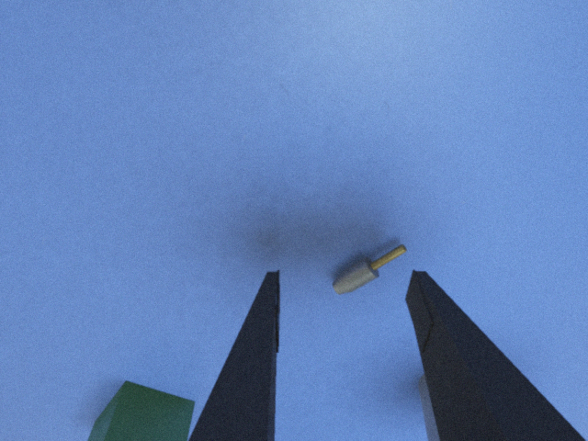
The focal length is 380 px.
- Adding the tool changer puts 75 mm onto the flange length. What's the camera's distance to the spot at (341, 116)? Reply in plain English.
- The spot at (341, 116) sits 139 mm from the camera.
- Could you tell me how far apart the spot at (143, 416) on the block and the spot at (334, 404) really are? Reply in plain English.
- Measured point to point, the spot at (143, 416) on the block and the spot at (334, 404) are 126 mm apart.
